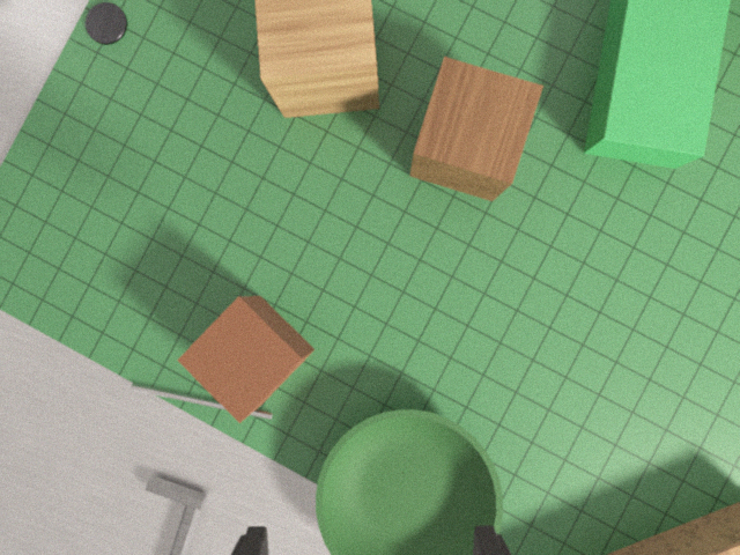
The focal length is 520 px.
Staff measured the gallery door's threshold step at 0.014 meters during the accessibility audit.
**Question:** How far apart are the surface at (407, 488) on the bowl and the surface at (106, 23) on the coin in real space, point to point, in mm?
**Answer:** About 272mm, straight-line.

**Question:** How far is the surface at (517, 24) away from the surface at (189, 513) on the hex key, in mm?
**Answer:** About 285mm, straight-line.

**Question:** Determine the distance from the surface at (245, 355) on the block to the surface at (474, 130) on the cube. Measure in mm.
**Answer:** My estimate is 132mm.

